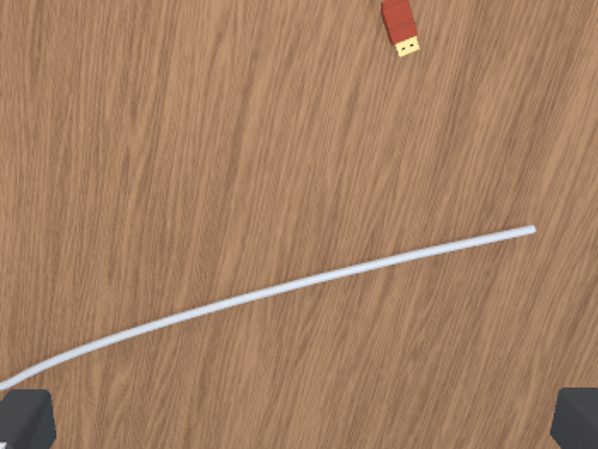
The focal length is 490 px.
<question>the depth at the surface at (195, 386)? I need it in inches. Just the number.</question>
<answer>15.3</answer>
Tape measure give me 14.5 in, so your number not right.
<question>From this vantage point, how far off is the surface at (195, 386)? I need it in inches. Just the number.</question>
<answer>14.5</answer>
